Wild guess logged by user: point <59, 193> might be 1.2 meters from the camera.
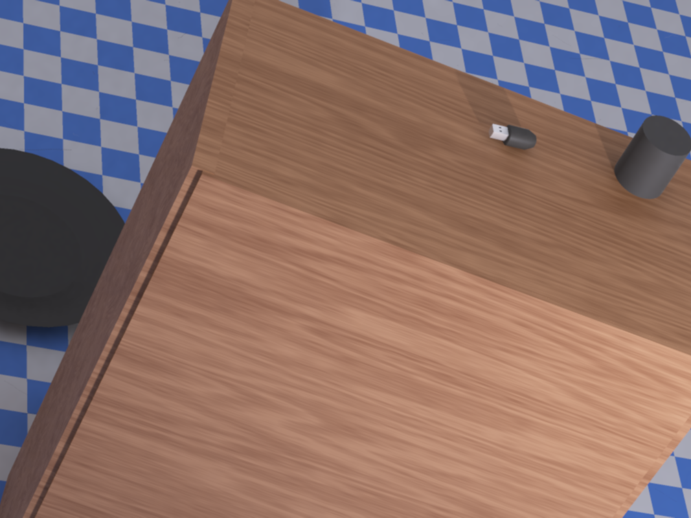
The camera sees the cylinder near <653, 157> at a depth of 1.71 meters.
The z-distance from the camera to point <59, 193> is 2.36 meters.
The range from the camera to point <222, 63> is 1.66 meters.
